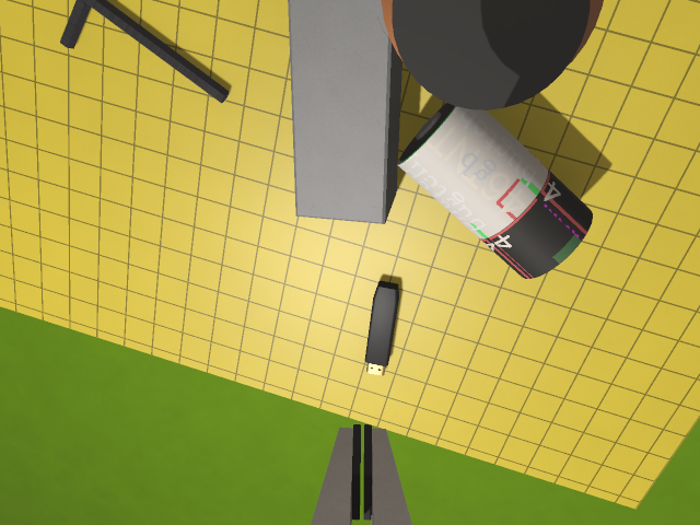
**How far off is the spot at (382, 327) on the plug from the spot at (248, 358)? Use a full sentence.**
The distance from the spot at (382, 327) on the plug to the spot at (248, 358) is 71mm.

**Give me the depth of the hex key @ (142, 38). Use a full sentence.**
The hex key @ (142, 38) sits 230mm from the camera.

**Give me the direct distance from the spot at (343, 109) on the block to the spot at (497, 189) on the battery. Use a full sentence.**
The distance from the spot at (343, 109) on the block to the spot at (497, 189) on the battery is 55mm.

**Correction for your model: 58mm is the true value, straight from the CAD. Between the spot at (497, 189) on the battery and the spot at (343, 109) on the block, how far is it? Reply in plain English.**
Straight-line distance, the spot at (343, 109) on the block to the spot at (497, 189) on the battery: 58mm.

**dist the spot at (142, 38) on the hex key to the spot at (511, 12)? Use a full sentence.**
The Euclidean distance from the spot at (142, 38) on the hex key to the spot at (511, 12) measures 181mm.

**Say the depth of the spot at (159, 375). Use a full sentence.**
The z-distance from the camera to the spot at (159, 375) is 1211mm.

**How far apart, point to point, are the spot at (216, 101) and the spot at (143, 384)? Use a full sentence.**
Between the spot at (216, 101) and the spot at (143, 384), the distance is 1081mm.

